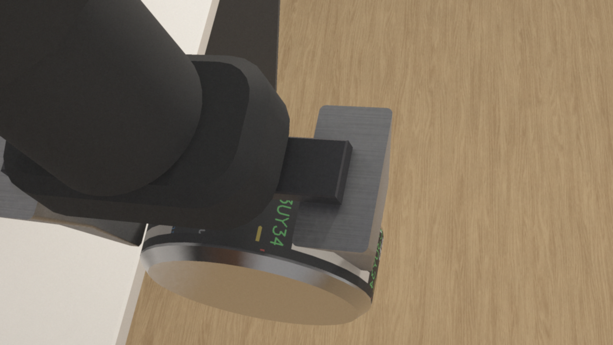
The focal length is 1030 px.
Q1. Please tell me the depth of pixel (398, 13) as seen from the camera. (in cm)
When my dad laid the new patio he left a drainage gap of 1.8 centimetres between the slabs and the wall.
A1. 200.7

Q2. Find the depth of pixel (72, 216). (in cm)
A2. 29.9

